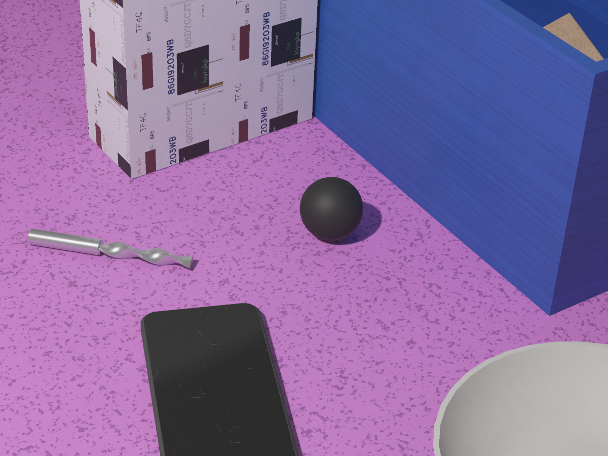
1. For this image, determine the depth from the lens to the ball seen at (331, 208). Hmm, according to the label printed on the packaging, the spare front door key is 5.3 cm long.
Roughly 85.8 cm.
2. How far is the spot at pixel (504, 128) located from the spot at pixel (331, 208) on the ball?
Roughly 12.1 cm.
